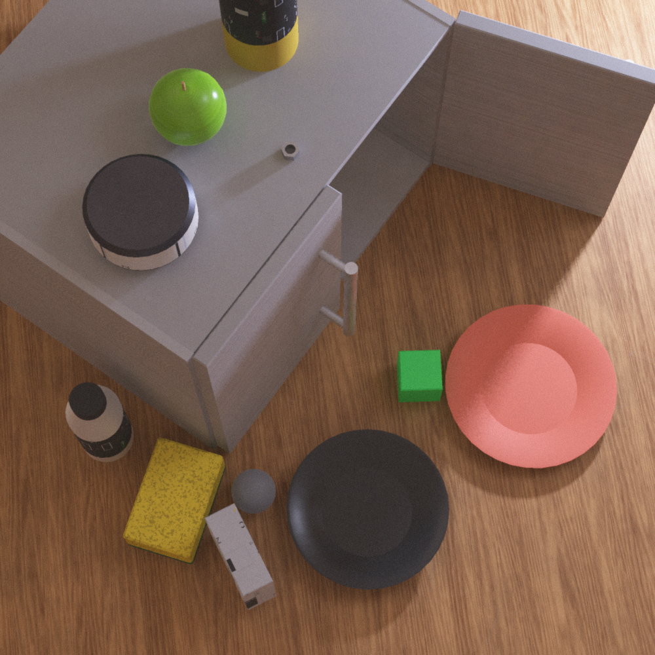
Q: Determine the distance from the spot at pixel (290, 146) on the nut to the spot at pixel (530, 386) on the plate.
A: 356mm
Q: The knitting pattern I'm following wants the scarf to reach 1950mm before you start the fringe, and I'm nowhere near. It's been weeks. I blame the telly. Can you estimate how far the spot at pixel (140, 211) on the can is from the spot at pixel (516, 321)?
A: 423mm
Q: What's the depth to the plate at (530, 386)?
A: 1303mm
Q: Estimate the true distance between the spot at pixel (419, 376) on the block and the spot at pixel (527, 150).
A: 232mm
